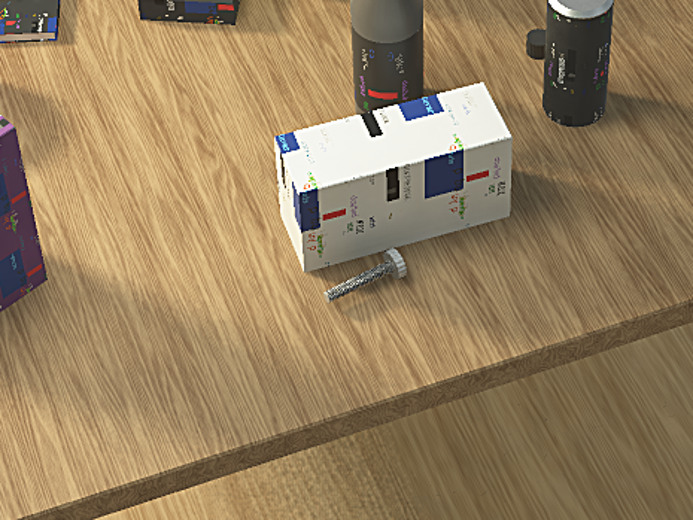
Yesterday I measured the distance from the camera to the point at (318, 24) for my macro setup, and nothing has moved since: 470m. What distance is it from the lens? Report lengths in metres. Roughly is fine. I think there's been a mix-up: it looks like 1.9m, not 470m.
